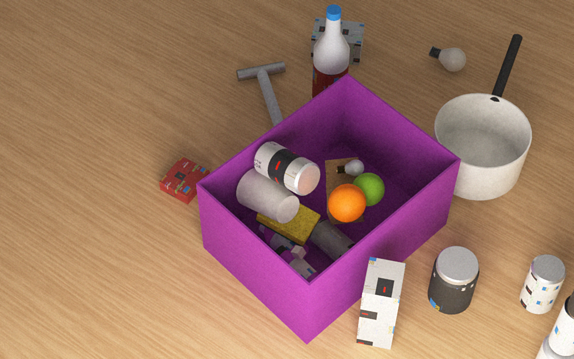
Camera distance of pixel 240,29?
2.42 m.

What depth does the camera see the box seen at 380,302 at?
1.79 m.

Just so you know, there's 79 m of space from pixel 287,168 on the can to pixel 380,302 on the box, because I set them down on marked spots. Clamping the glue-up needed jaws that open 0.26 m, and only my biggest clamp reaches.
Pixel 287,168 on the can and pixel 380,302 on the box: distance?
Roughly 0.3 m. The 79 m figure must have the wrong number or unit.

